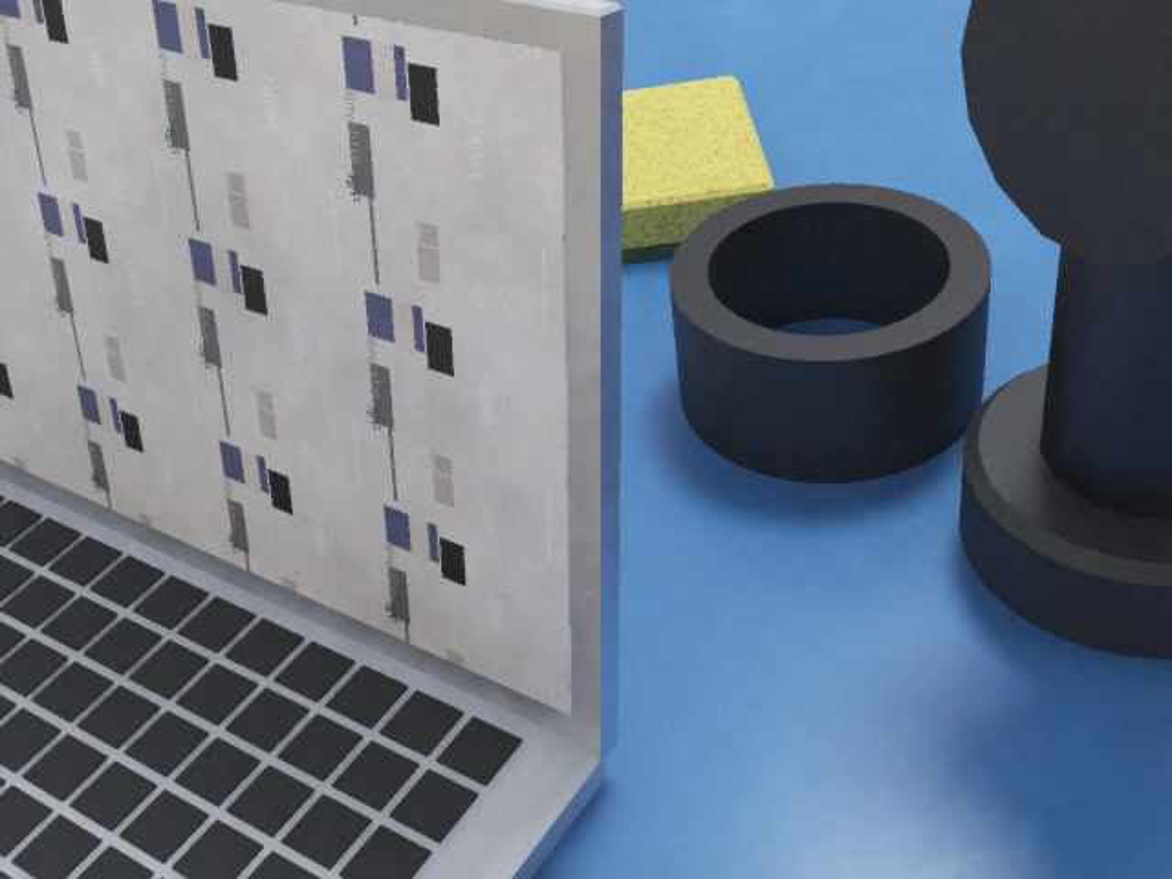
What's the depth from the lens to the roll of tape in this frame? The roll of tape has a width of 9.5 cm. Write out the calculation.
Actual size = 9.5 cm (your figure)
Edge pixels: (674, 333), (986, 333)
Size in the image = 986 - 674 = 312 px
Focal length ≈ 1450 px
Depth = focal length * actual size / size in the image = 1450 * 9.5 / 312 = 44.2 cm
